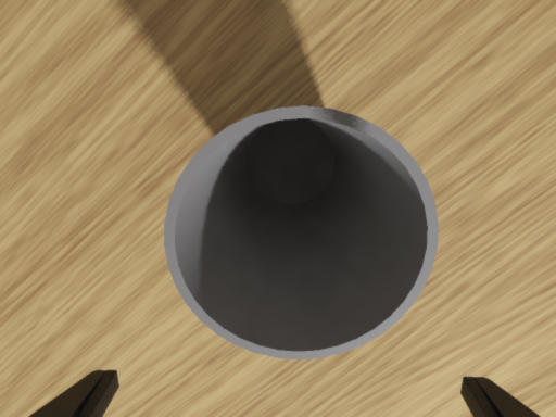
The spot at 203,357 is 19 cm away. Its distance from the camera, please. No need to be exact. 19 cm
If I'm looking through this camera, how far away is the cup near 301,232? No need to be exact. 14 cm
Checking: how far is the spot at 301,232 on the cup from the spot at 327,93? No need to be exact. 5 cm
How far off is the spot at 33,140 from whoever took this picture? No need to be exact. 16 cm
